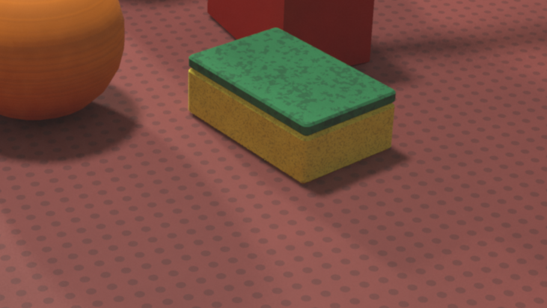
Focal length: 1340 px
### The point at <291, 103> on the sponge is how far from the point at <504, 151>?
107 millimeters

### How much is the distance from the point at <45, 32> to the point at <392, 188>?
168 millimeters

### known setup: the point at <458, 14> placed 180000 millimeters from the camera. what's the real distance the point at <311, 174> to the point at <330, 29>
113 millimeters

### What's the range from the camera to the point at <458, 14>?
I think there's been a mix-up: it looks like 761 millimeters, not 180000 millimeters.

